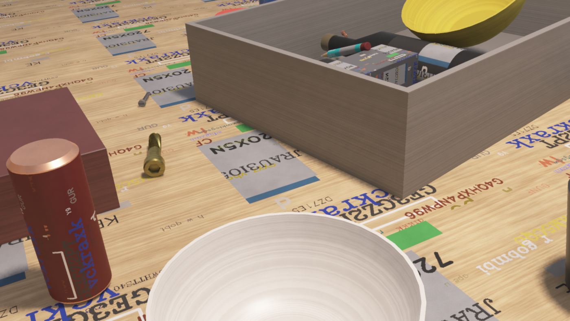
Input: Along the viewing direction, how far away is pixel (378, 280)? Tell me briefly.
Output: Somewhere near 42.2 centimeters.
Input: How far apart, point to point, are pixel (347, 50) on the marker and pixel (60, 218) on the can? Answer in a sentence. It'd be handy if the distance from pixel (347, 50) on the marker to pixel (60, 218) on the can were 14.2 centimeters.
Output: It's about 50.4 centimeters.
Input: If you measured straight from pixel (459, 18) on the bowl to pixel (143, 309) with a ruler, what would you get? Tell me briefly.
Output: About 67.6 centimeters apart.
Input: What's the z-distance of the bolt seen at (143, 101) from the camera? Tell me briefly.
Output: About 83.9 centimeters.
